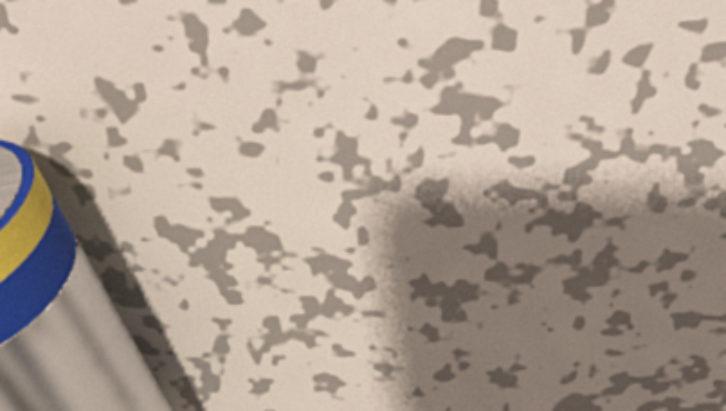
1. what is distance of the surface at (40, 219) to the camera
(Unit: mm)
138mm.
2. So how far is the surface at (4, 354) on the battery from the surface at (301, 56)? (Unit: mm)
55mm.
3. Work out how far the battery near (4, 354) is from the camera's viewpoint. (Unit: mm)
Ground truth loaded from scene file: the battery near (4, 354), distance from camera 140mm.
140mm.
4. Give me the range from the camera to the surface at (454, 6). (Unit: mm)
144mm.
